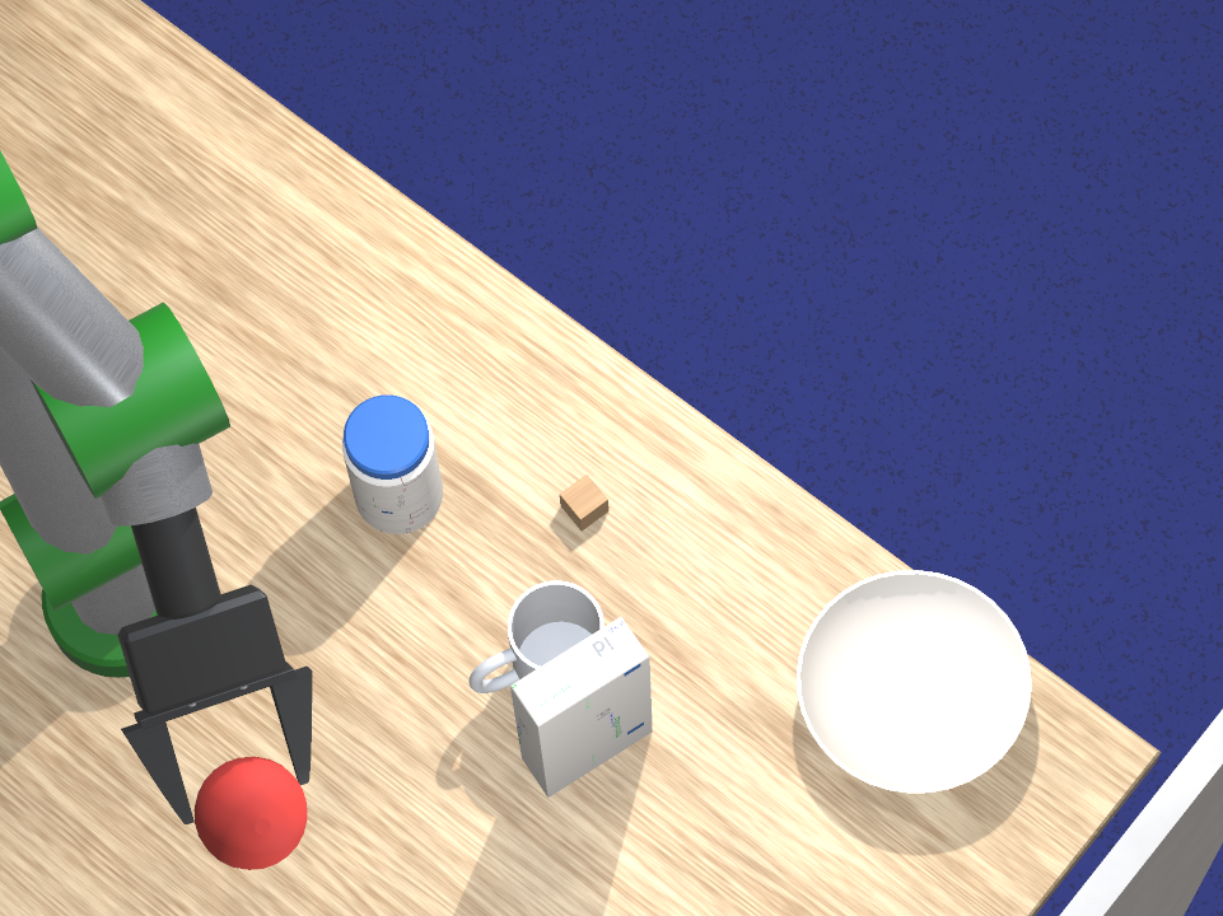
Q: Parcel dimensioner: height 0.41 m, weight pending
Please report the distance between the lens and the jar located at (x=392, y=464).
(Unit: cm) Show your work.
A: Real span: about 6.6 cm
Opposite edges: (348, 473), (437, 455)
Apparent span = sqrt((437 - 348)^2 + (473 - 455)^2) = 91 px
Focal length: about 3550 px
Depth = focal length * real span / apparent span = 3550 * 6.6 / 91 = 257.5 cm
